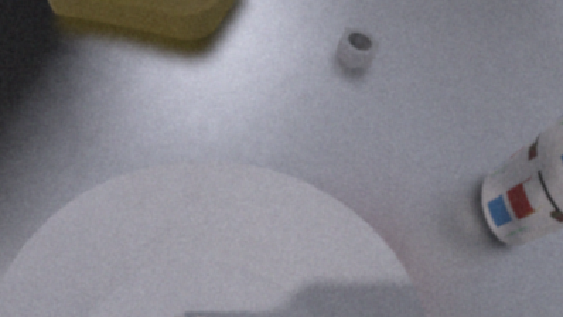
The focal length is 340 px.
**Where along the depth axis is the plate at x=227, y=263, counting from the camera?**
15.6 cm

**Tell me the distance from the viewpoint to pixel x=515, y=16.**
31.5 cm

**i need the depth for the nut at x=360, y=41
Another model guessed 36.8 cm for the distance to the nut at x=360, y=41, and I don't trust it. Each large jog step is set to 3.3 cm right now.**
23.3 cm

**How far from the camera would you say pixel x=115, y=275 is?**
14.2 cm

